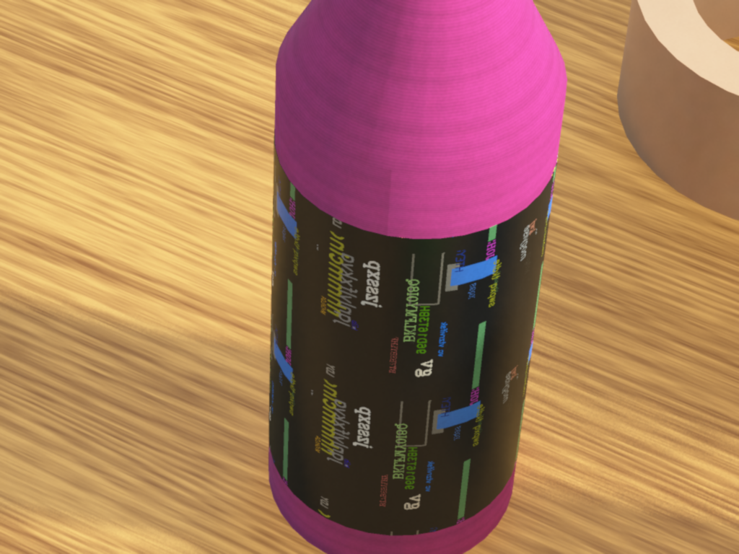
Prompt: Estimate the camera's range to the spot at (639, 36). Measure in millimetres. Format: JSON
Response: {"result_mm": 743}

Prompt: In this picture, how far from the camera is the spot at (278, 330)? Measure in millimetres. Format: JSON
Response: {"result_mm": 613}

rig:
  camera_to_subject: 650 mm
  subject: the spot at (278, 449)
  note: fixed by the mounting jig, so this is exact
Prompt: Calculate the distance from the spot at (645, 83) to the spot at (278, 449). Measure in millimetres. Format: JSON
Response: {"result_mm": 184}

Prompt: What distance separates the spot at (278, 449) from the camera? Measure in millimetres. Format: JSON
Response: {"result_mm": 650}

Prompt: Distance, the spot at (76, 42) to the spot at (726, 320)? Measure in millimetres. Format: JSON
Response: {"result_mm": 233}

